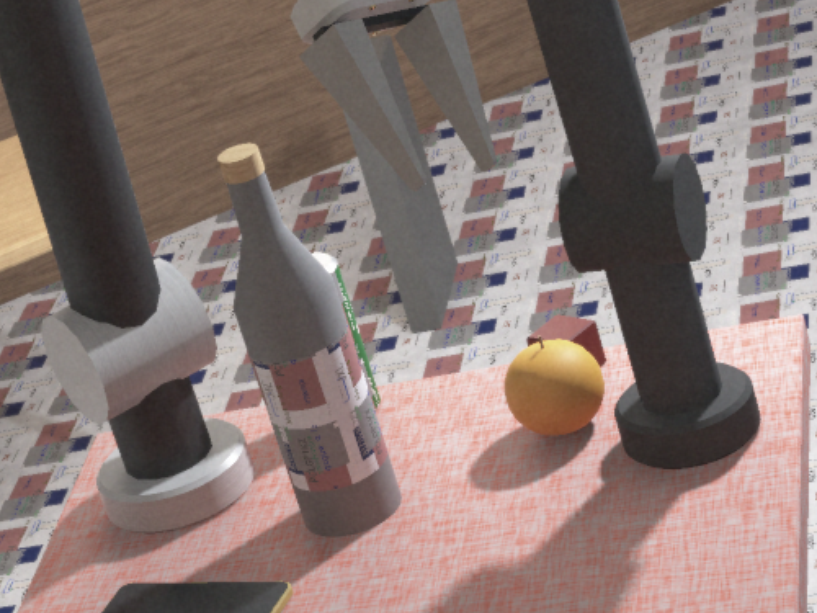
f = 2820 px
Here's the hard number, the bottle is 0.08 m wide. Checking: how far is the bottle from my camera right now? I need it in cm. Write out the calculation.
True size = 8.0 cm (as stated)
Endpoints: (248, 354), (347, 323)
Size in pixels = √((347 − 248)² + (354 − 323)²) = 104 px
Depth = focal length × true size ÷ size in pixels = 2820 × 8.0 ÷ 104 = 216.9 cm
